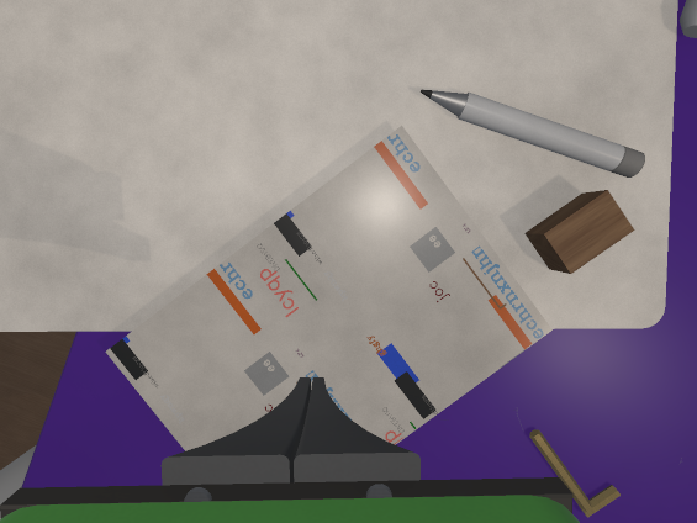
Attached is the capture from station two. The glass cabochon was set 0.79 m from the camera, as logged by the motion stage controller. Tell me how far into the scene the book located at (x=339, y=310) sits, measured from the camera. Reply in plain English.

The distance from the camera to the book located at (x=339, y=310) is 0.253 m.

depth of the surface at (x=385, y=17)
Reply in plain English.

Seen from the camera, the surface at (x=385, y=17) lies at a depth of 0.249 m.

